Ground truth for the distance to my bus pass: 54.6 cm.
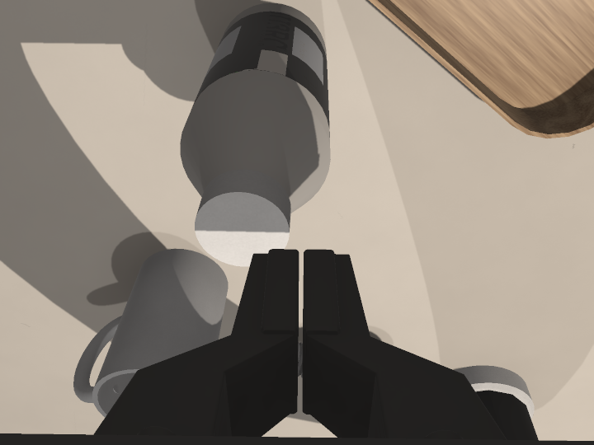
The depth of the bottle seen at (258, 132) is 18.1 cm.
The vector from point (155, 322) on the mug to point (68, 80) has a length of 14.7 cm.
